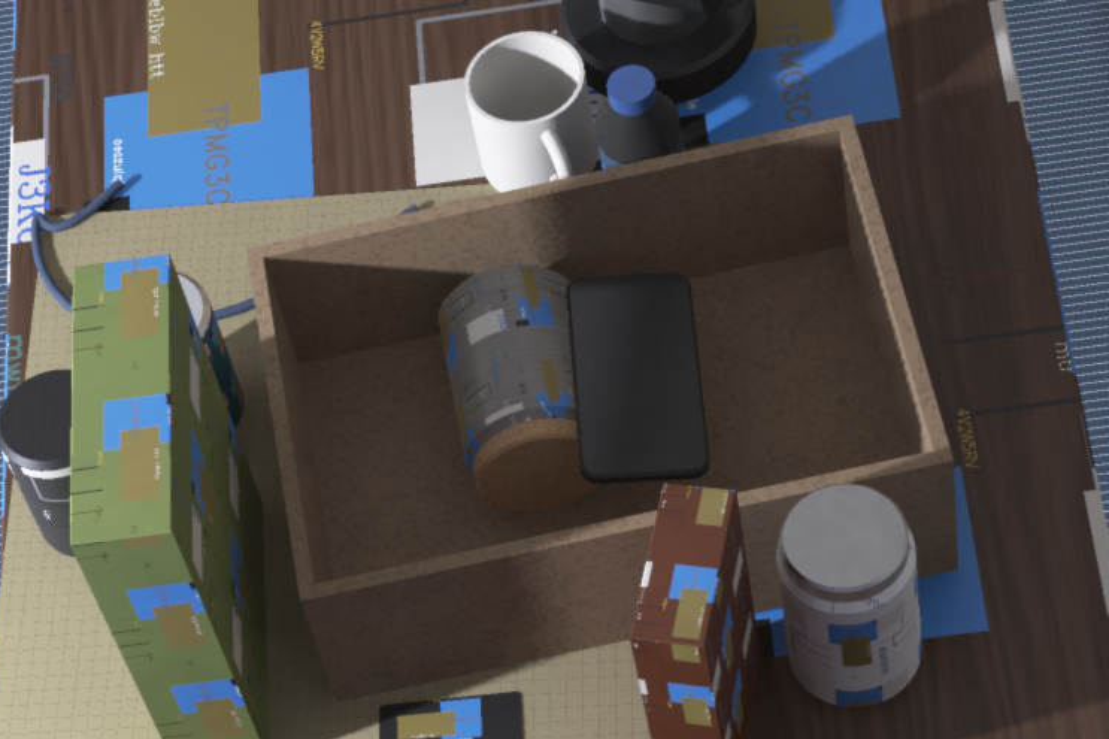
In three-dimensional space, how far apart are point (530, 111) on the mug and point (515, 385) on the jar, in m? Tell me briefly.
Close to 0.3 m.
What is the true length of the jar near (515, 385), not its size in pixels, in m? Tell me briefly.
I'd put the jar near (515, 385) at 0.15 m.
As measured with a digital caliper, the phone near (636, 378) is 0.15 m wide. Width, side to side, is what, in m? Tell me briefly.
0.15 m
